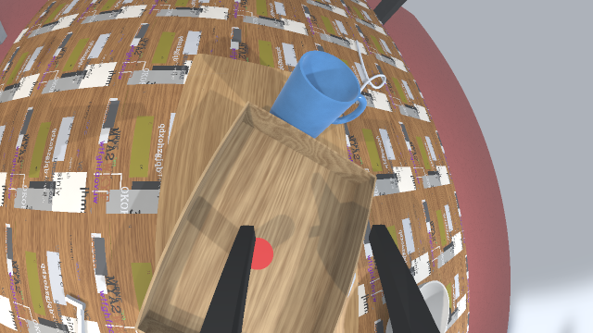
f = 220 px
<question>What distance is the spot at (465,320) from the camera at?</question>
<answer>33.8cm</answer>
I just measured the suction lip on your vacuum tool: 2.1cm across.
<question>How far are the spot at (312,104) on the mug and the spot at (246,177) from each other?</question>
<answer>11.3cm</answer>
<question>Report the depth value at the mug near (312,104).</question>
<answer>21.4cm</answer>
